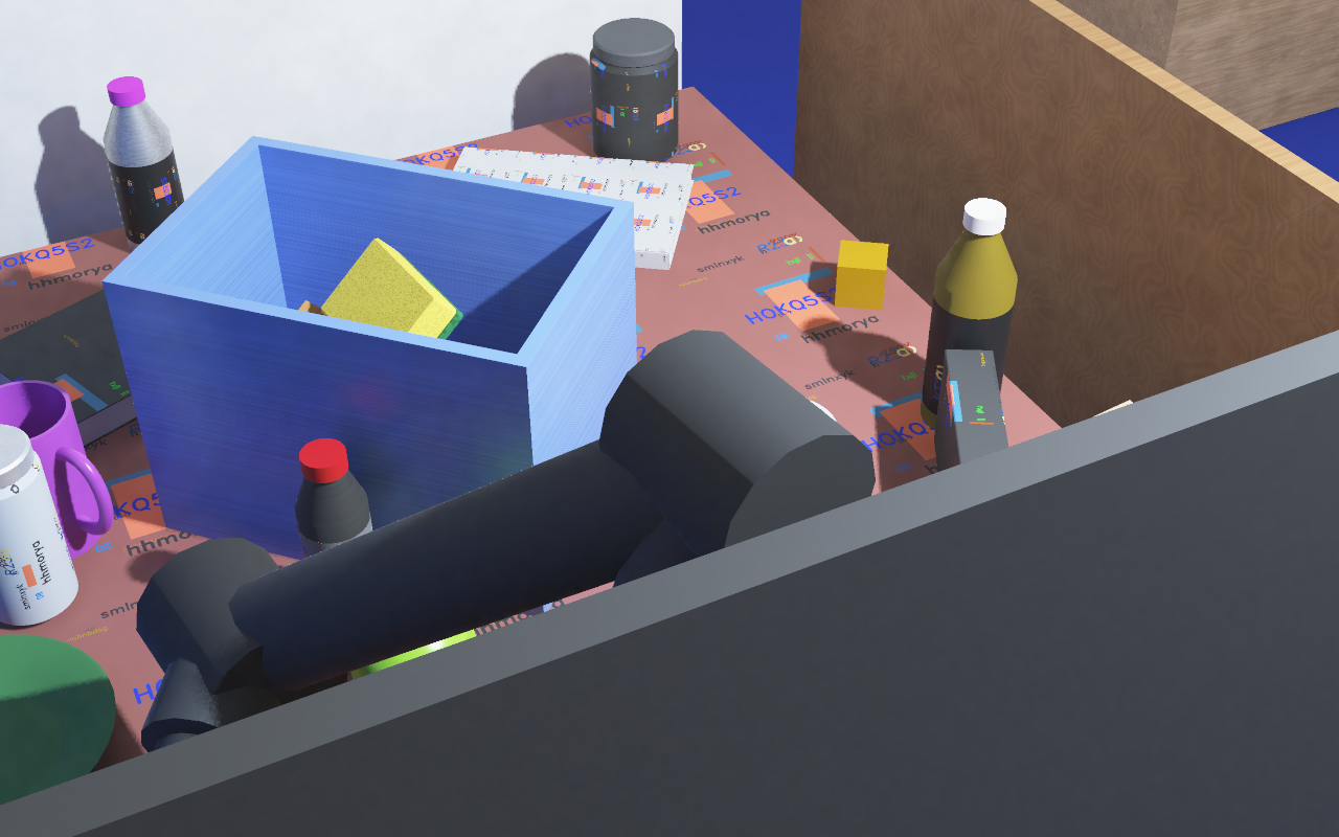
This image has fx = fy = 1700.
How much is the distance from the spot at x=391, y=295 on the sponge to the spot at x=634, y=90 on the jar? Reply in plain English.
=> The distance from the spot at x=391, y=295 on the sponge to the spot at x=634, y=90 on the jar is 51.6 cm.
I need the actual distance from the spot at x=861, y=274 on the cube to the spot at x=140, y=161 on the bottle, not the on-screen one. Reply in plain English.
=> Measured point to point, the spot at x=861, y=274 on the cube and the spot at x=140, y=161 on the bottle are 62.8 cm apart.
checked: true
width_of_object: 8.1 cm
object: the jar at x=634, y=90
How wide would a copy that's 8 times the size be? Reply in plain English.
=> It works out to 64.8 cm.
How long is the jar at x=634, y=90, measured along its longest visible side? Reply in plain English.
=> The span of the jar at x=634, y=90 along its longest direction is 13.2 cm.
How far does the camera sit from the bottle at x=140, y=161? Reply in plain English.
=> Relative to the camera, the bottle at x=140, y=161 sits at a depth of 146.7 cm.
